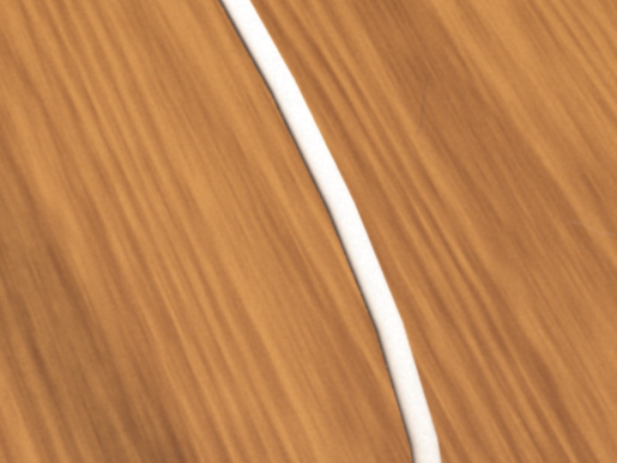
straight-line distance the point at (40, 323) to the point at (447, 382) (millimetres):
115
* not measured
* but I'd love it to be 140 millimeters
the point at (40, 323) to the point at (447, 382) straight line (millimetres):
115
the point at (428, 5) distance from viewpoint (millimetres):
809
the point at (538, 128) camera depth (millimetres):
776
